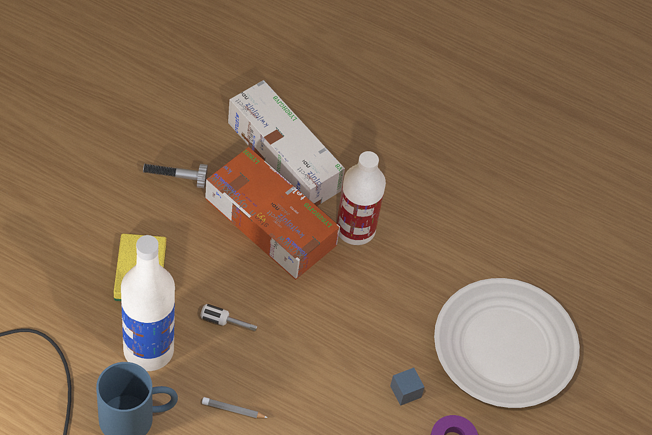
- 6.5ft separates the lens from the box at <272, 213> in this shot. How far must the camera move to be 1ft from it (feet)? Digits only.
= 5.5
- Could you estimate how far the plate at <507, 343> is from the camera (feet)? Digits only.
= 6.4
